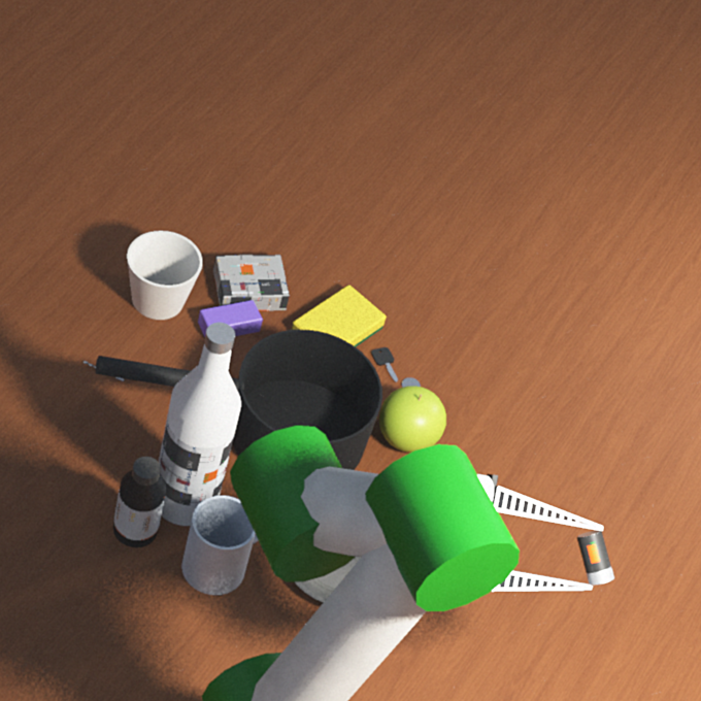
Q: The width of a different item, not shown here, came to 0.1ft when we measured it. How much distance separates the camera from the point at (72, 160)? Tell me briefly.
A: 8.8ft.
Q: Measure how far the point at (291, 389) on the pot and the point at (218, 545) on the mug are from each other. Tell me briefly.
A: About 0.8ft, straight-line.
